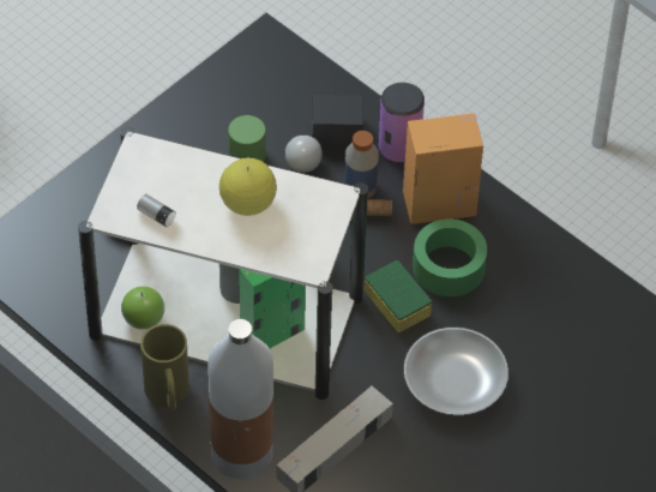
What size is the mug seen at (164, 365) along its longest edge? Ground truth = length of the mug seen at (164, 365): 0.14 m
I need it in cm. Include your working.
Actual size ≈ 14.0 cm (your figure)
So the length is 14.0 cm.
